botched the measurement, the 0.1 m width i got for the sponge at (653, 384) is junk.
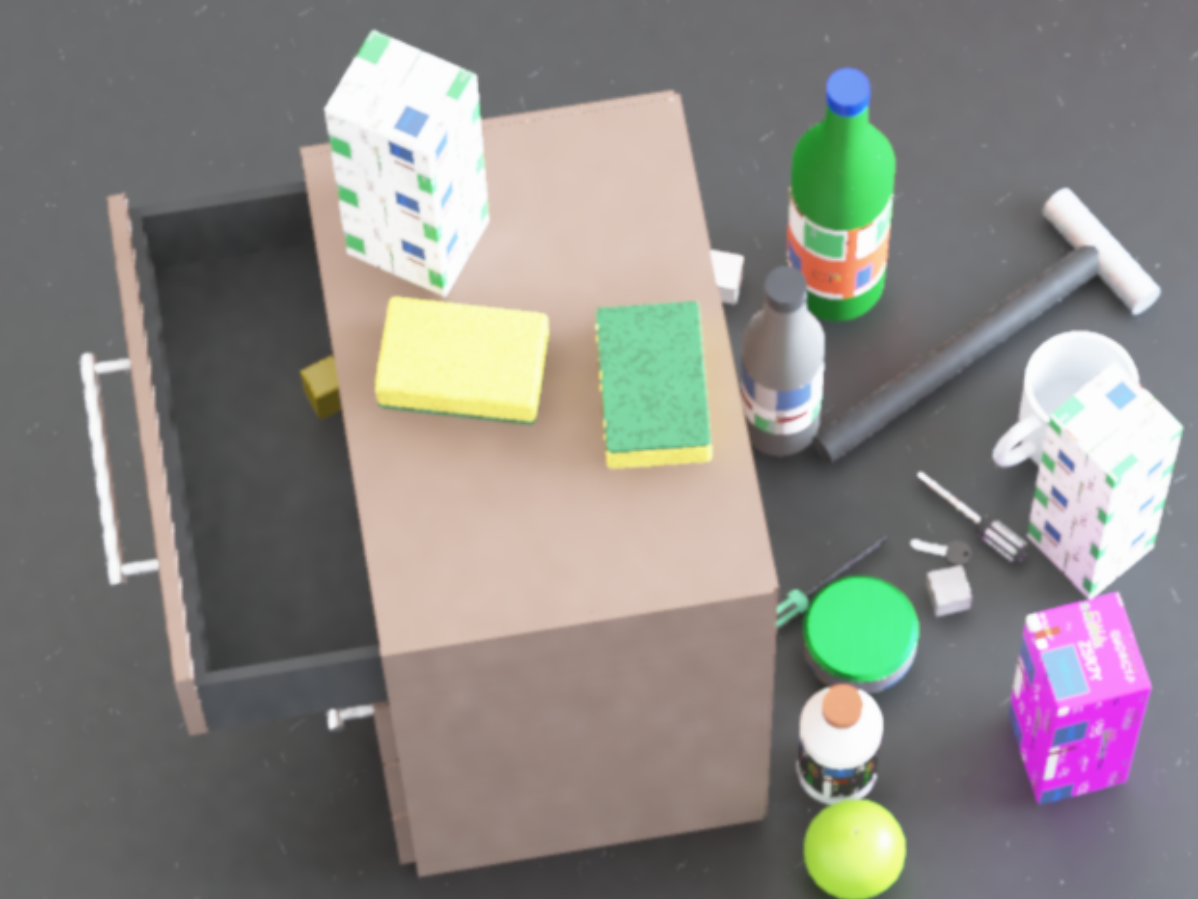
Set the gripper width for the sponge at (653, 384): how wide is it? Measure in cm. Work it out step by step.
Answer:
Depth ≈ 285.4 cm
Endpoints: (603, 388), (705, 380)
Size in the image = √((705 - 603)² + (388 - 380)²) = 102 px
Focal length ≈ 4380 px
True size = depth · size in the image / focal length = 285.4 · 102 / 4380 = 6.6 cm
